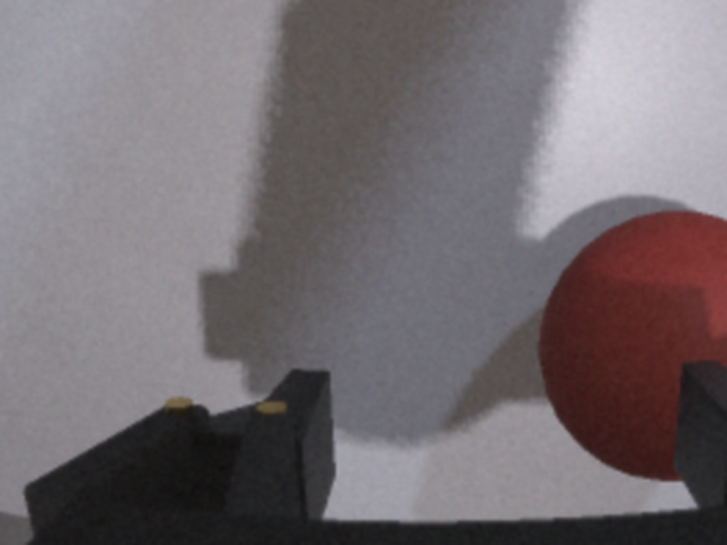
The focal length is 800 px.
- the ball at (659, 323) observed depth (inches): 6.1
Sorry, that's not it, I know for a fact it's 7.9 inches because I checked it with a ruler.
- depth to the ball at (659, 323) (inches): 7.9
